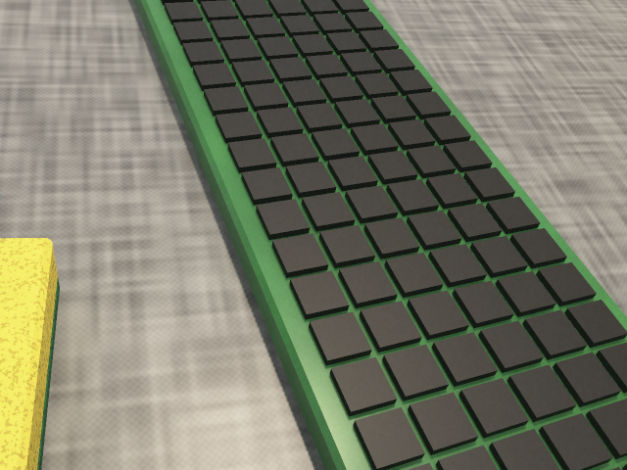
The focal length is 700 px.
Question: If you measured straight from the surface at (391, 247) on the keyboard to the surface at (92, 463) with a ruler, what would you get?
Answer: 127 millimetres

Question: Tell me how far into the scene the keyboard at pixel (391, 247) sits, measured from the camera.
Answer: 264 millimetres

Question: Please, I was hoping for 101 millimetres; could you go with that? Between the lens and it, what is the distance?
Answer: 264 millimetres

